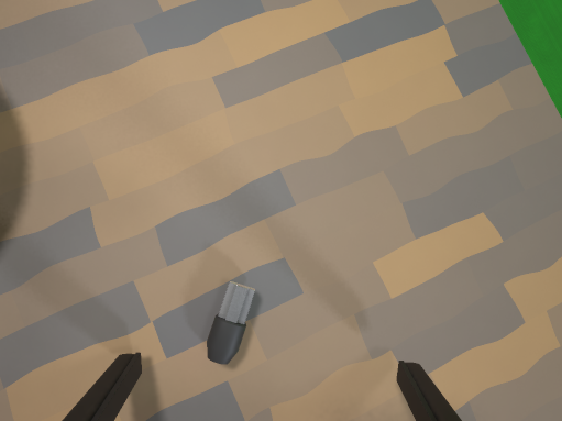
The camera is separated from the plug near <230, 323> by 13.6 cm.
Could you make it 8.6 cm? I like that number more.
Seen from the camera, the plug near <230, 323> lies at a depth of 13.6 cm.
